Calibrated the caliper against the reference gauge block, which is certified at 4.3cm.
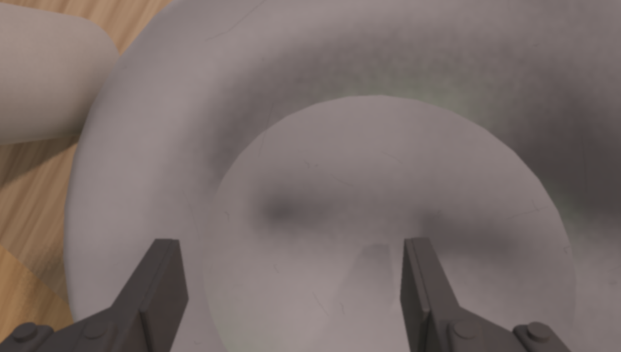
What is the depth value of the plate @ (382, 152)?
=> 15.8cm
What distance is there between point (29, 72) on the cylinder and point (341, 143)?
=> 9.5cm
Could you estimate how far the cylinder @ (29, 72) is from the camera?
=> 14.5cm
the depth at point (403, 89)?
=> 15.2cm
